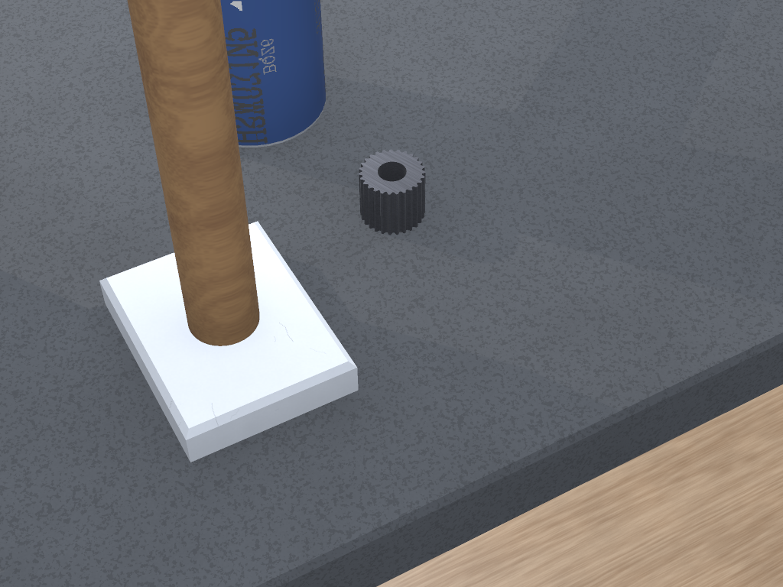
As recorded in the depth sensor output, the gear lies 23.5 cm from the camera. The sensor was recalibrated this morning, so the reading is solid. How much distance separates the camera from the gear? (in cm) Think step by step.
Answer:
Depth ≈ 23.5 cm (given)
There's nothing to calculate: the depth is 23.5 cm.
